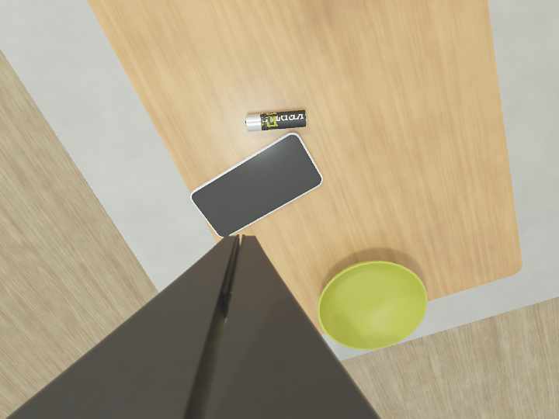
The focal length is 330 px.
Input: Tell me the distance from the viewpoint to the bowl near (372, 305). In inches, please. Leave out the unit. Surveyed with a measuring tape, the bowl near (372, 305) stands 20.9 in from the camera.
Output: 20.9
